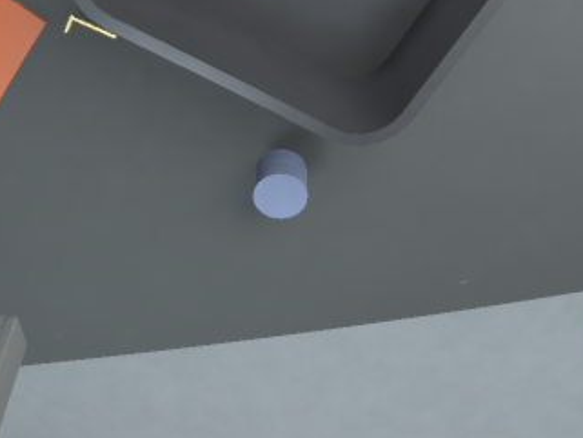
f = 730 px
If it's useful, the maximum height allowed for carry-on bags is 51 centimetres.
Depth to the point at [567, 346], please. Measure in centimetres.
153 cm.

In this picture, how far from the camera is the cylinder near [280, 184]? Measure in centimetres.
49.7 cm.

